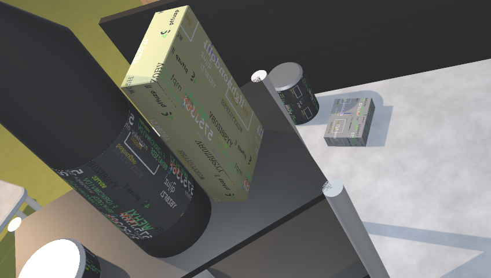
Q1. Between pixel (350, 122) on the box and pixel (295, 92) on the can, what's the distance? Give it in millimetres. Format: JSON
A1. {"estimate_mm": 116}

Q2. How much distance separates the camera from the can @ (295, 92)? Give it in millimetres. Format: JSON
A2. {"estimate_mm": 1024}

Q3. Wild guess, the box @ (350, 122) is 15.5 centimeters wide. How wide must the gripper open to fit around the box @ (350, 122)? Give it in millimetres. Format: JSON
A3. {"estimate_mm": 78}

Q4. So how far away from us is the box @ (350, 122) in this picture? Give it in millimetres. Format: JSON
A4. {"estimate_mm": 1004}

